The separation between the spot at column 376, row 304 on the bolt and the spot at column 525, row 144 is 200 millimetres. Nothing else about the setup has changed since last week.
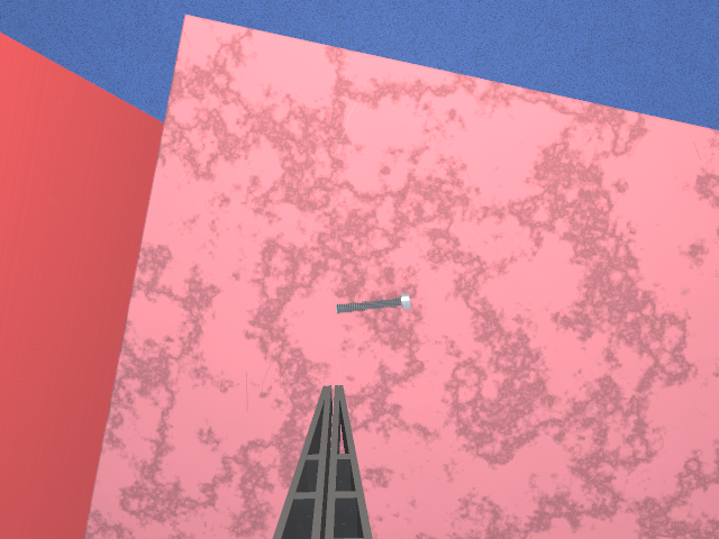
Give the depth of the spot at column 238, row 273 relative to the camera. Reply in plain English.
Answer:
The spot at column 238, row 273 has a depth from the camera of 427 millimetres.
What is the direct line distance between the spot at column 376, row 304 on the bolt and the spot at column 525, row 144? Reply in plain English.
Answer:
The 3D distance between the spot at column 376, row 304 on the bolt and the spot at column 525, row 144 comes to 200 millimetres.
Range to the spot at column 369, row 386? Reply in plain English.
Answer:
Seen from the camera, the spot at column 369, row 386 lies at a depth of 428 millimetres.
